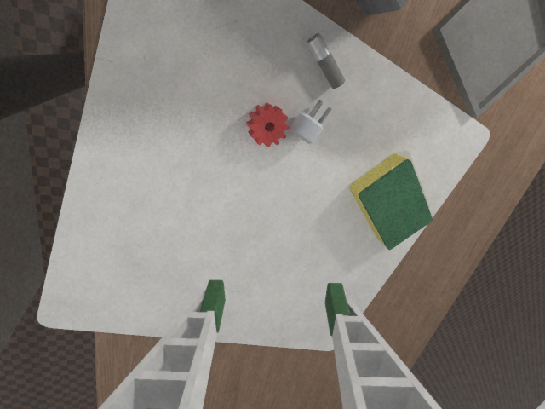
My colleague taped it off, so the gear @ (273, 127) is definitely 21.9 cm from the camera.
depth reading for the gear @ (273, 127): 21.9 cm
